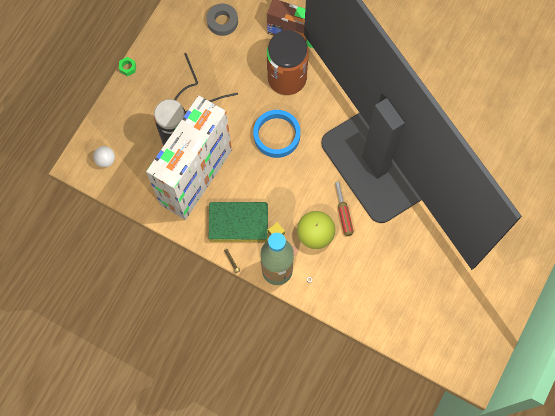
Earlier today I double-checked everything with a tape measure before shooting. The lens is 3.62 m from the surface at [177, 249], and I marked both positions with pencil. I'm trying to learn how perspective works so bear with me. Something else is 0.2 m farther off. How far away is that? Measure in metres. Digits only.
3.82
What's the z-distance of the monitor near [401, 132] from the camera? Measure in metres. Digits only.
2.3
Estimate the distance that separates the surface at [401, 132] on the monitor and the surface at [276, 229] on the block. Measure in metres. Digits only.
0.46
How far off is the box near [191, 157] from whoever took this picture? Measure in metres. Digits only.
2.32
